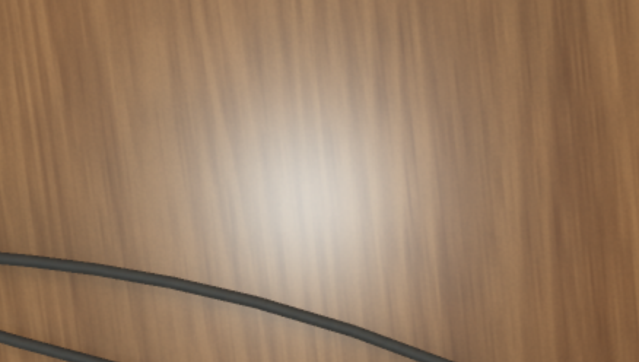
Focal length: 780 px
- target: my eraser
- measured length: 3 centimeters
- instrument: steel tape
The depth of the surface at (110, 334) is 20.3 centimeters.
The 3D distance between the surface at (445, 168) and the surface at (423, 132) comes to 1.1 centimeters.
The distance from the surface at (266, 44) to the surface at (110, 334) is 8.6 centimeters.
